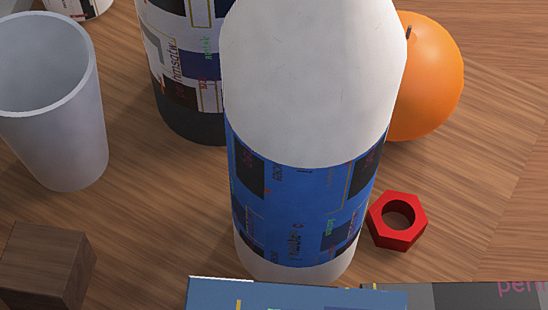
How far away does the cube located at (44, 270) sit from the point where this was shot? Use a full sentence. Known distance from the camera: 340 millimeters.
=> Relative to the camera, the cube located at (44, 270) sits at a depth of 340 millimeters.
